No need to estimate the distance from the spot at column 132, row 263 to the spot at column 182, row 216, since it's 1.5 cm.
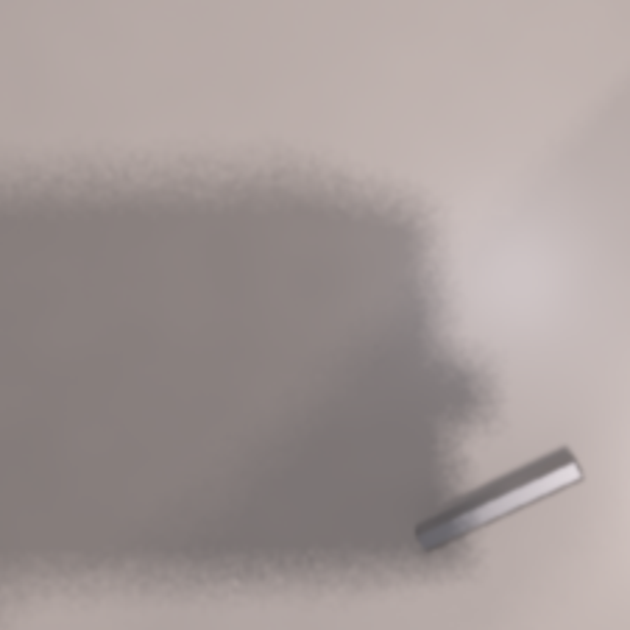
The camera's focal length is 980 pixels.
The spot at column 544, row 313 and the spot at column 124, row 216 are 9.2 cm apart.
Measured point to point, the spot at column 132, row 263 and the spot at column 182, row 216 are 1.5 cm apart.
